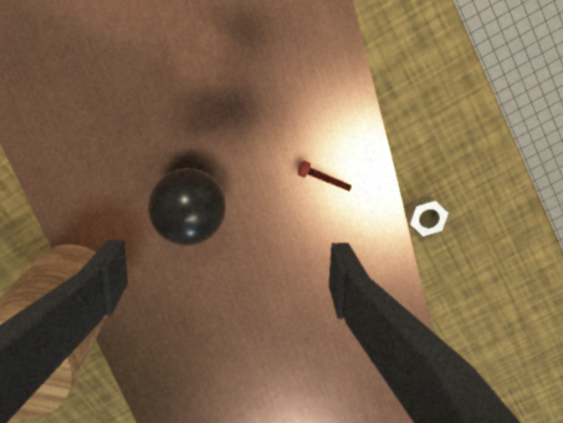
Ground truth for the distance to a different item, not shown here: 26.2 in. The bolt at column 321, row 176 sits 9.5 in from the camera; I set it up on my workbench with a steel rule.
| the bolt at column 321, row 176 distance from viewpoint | 9.5 in |
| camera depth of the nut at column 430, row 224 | 10.1 in |
